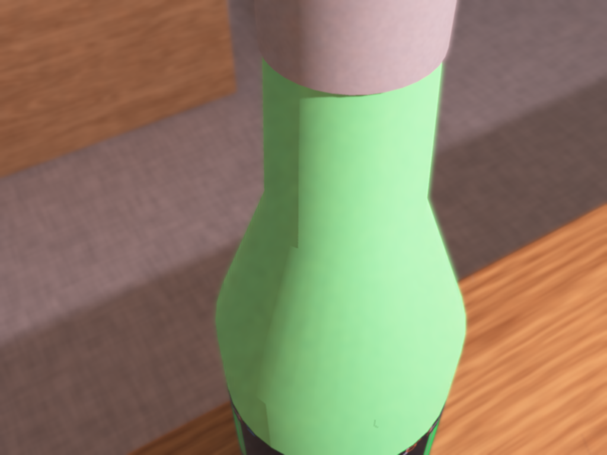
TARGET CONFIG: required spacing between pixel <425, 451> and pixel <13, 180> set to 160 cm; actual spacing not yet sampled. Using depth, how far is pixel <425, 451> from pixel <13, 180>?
122.4 cm
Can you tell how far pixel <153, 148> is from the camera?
130.9 cm
